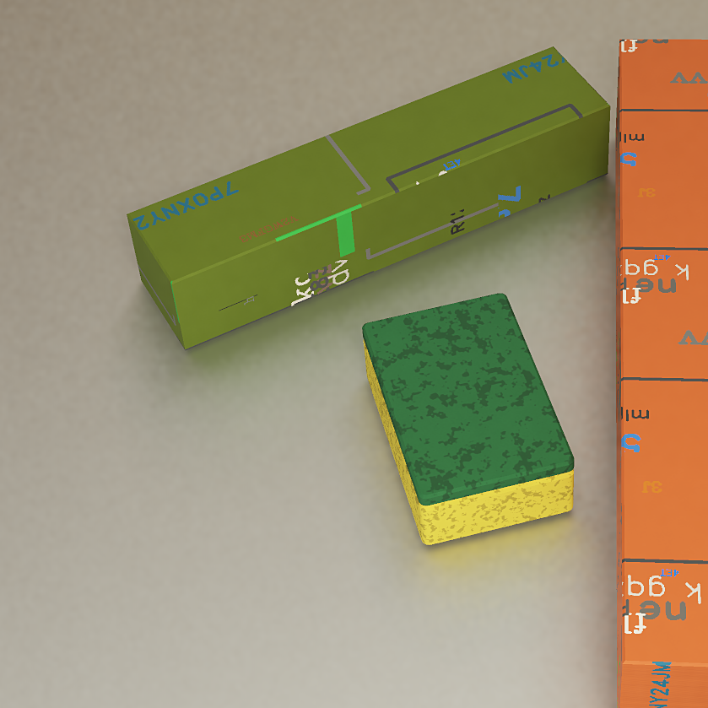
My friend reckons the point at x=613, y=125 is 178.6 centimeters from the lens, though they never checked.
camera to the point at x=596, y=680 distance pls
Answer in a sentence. The distance from the camera to the point at x=596, y=680 is 64.6 centimeters.
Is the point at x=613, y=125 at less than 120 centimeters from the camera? yes
